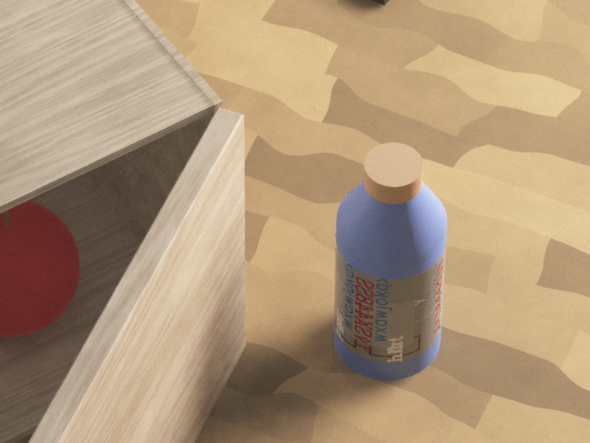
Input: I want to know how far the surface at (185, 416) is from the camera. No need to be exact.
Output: Roughly 192cm
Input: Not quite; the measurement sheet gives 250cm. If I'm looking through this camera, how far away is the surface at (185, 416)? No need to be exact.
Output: 250cm
